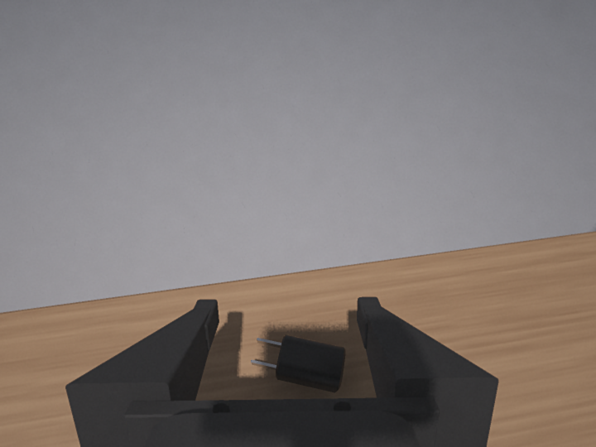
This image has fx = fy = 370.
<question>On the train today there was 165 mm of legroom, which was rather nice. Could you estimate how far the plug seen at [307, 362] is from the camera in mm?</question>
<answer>204 mm</answer>
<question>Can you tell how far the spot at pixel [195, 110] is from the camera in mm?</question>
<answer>1322 mm</answer>
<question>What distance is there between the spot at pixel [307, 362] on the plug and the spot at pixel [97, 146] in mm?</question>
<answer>1249 mm</answer>
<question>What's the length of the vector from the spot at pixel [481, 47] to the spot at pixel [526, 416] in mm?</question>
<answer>1740 mm</answer>
